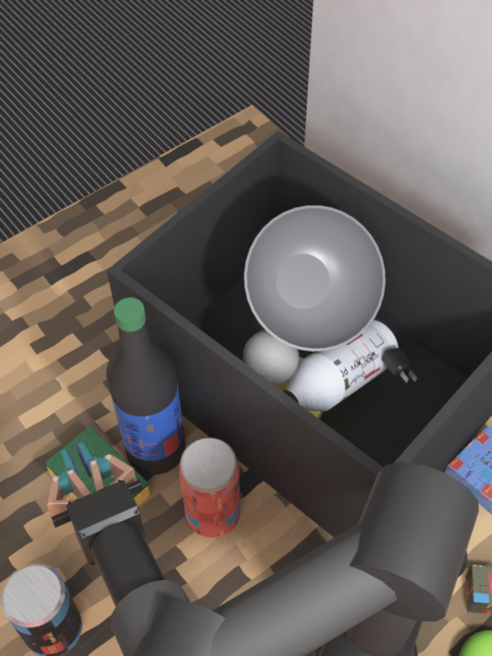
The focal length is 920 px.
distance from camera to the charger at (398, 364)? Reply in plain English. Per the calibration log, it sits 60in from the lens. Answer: That's given as 60in.
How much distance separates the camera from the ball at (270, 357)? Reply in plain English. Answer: 57.2in from the camera.
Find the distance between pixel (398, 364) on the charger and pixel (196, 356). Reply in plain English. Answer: I get 13.8in.
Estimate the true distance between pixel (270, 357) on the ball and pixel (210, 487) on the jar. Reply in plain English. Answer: 9.2in
